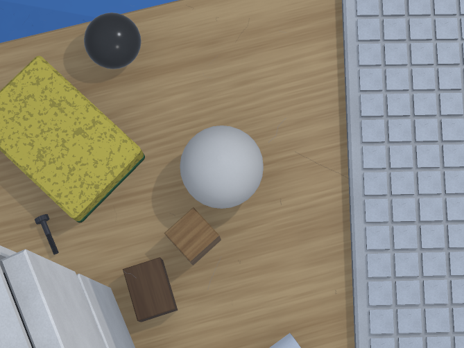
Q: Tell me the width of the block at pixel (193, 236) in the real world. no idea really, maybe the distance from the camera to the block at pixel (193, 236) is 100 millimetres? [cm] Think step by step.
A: Distance from the camera ≈ 61.0 cm
Edge pixels: (178, 249), (207, 222)
Apparent size = √((207 - 178)² + (249 - 222)²) = 40 px
Focal length ≈ 900 px
Physical size = distance from the camera × apparent size / focal length = 61.0 × 40 / 900 = 2.7 cm
